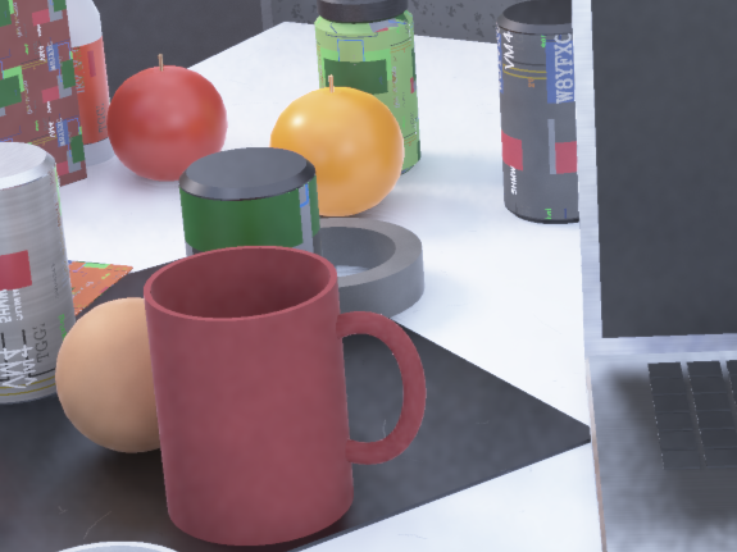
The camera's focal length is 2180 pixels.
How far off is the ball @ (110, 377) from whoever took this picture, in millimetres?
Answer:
998
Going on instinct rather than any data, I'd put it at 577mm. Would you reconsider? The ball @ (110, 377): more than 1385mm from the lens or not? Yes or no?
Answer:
No.
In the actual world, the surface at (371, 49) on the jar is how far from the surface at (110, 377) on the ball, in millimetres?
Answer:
408
